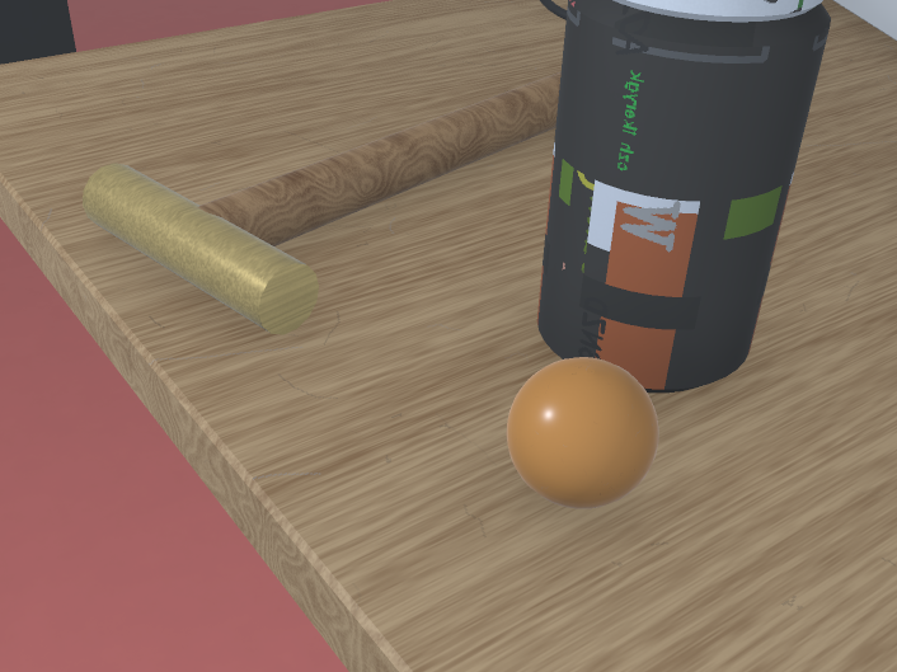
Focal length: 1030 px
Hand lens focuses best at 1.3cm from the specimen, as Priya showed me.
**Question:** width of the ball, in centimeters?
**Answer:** 4.1 centimeters

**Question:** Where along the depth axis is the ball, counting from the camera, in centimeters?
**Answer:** 27.2 centimeters

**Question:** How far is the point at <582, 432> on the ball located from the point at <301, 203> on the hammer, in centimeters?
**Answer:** 18.4 centimeters

